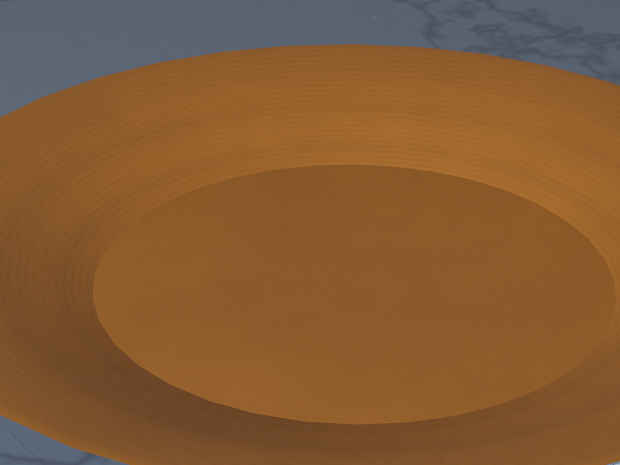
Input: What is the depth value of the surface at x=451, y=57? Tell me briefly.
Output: Around 0.493m.
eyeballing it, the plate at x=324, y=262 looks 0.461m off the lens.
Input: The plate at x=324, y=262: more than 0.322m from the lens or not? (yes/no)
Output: yes
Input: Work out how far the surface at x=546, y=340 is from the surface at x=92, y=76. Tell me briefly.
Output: roughly 0.19m
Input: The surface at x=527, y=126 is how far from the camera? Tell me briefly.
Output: Depth: 0.47m.
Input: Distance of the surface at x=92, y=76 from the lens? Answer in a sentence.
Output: The camera is 0.53m from the surface at x=92, y=76.
